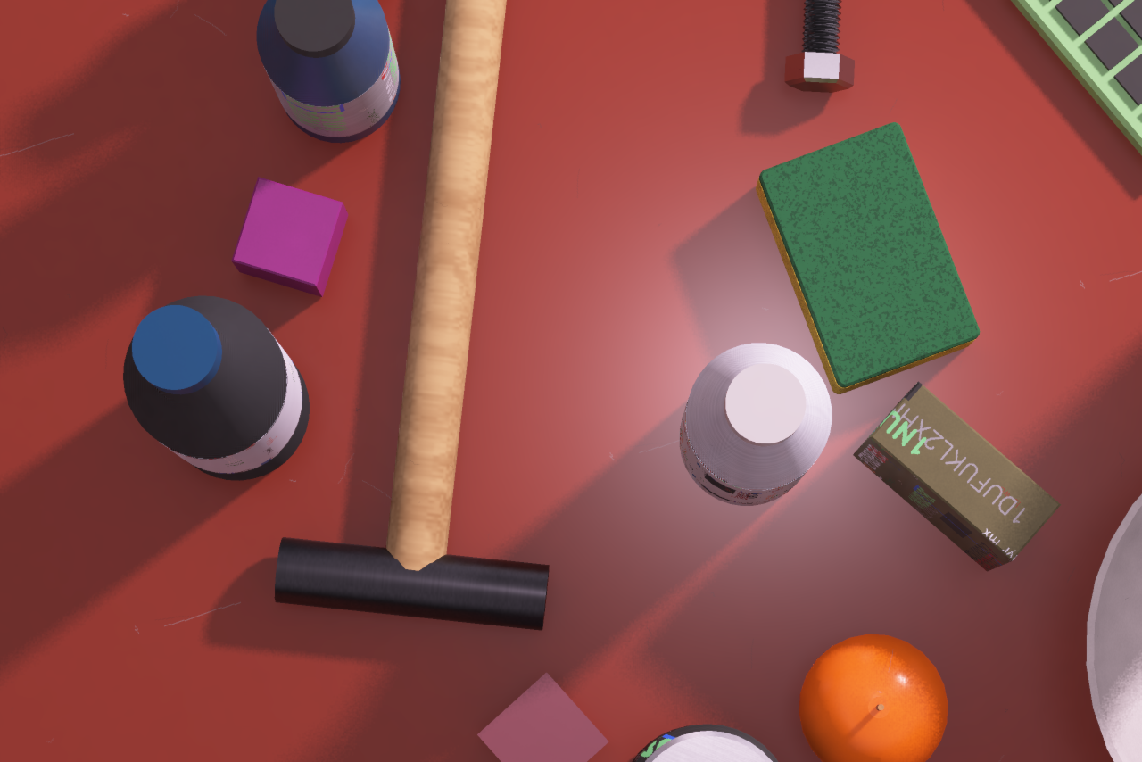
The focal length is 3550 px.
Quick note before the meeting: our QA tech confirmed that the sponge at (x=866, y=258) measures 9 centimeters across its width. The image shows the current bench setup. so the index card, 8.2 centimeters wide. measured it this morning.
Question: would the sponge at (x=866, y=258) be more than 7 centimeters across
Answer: Yes

